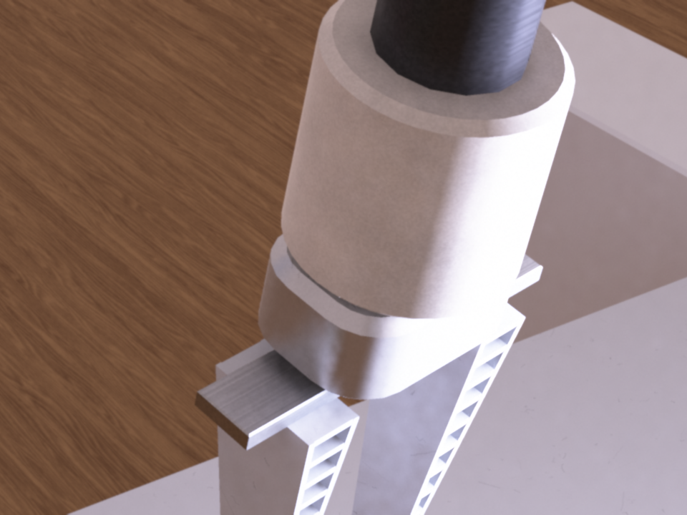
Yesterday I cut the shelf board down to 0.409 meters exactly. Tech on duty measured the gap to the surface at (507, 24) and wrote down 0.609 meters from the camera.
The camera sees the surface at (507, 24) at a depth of 0.609 meters.
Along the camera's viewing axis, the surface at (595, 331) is 1.722 meters out.
